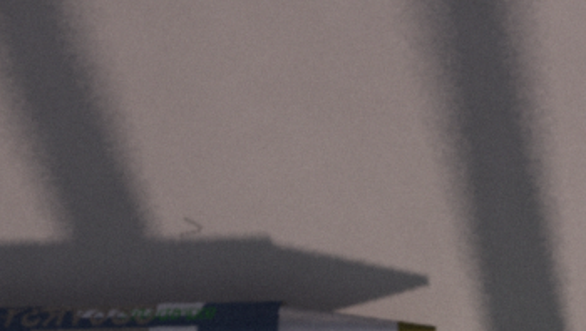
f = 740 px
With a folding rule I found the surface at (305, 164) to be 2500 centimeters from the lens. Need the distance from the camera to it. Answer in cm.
2500 centimeters can't be right. It looks like about 13.2 centimeters.

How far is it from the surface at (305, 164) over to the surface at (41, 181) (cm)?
4.6 centimeters.

